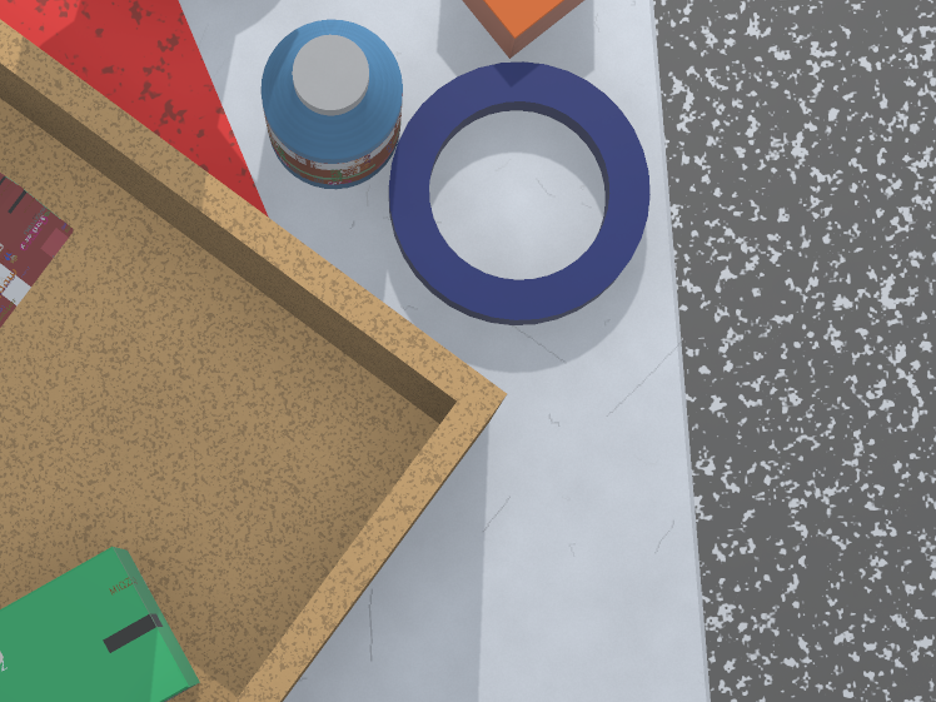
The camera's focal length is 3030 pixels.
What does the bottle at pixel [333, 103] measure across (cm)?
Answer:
5.5 cm
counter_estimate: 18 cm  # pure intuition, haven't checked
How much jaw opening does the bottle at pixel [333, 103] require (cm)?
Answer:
5.5 cm
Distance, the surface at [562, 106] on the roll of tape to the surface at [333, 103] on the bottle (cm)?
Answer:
14 cm
